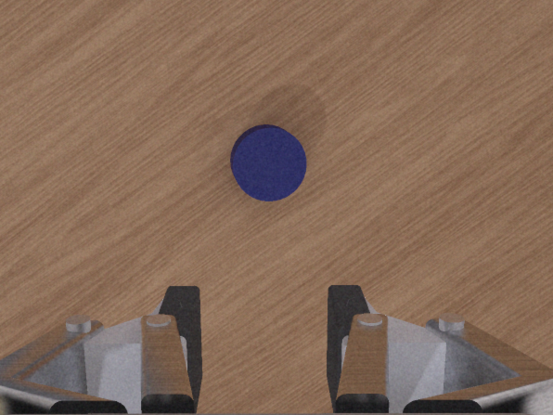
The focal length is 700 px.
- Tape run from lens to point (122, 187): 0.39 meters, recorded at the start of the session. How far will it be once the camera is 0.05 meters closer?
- That comes to 0.34 meters.
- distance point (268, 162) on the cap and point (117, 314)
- It comes to 0.13 meters.
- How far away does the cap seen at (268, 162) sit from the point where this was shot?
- 0.38 meters from the camera.
